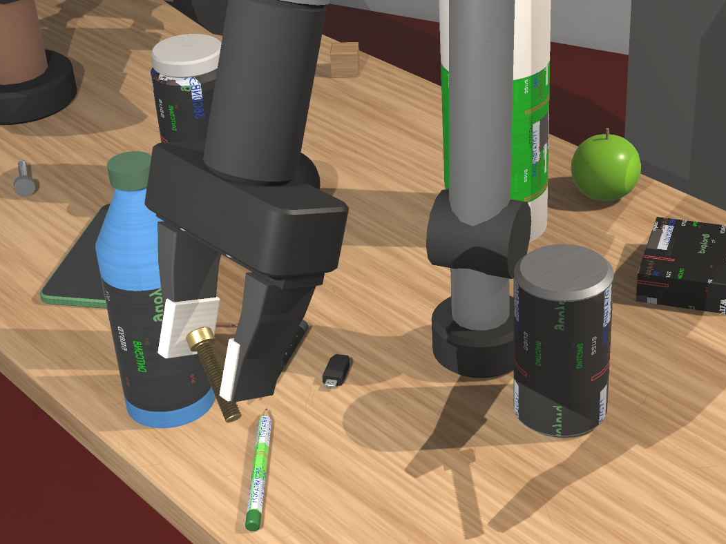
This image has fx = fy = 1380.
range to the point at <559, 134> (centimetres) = 323
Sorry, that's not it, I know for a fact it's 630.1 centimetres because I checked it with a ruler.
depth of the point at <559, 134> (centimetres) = 630.1
